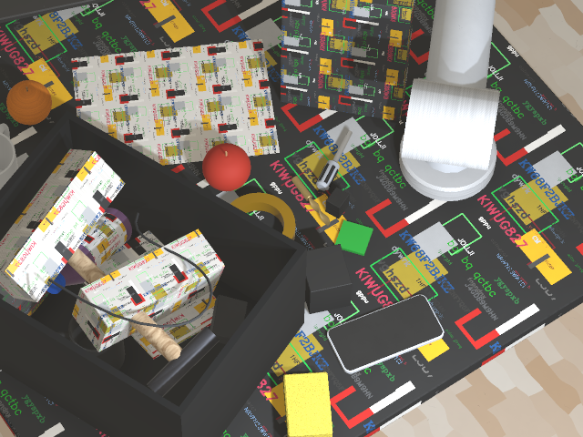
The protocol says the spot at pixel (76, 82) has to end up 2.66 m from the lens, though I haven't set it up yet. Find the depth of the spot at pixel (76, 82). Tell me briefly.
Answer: Close to 3.32 m.
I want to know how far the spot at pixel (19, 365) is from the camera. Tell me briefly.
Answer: About 3.01 m.
